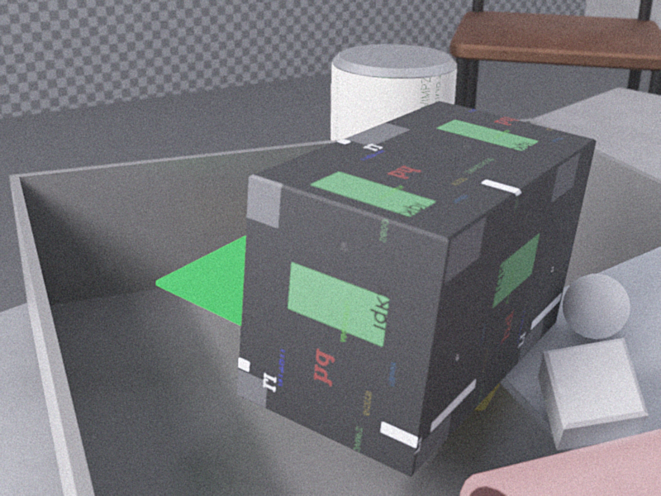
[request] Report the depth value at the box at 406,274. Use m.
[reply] 0.245 m
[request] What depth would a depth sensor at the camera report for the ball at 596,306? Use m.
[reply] 0.336 m
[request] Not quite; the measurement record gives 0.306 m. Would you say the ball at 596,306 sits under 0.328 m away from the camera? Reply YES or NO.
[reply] YES
